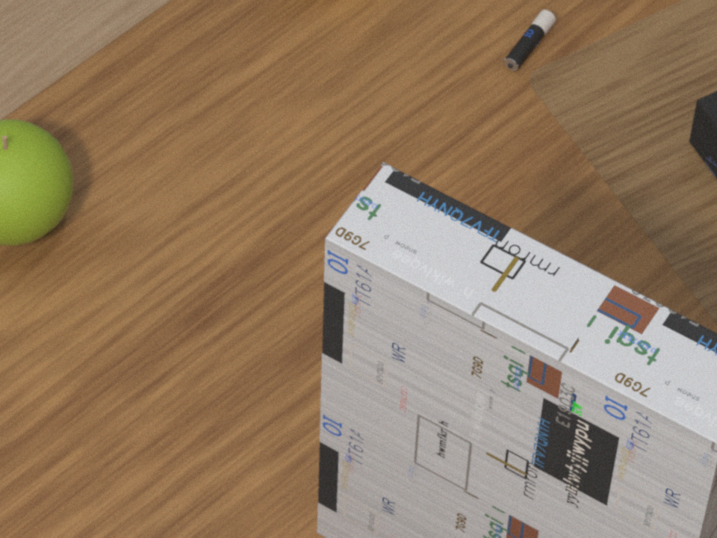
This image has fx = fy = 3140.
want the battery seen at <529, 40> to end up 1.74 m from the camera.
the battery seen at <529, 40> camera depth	1.86 m
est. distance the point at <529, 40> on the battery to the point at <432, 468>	0.39 m
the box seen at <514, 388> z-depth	1.45 m
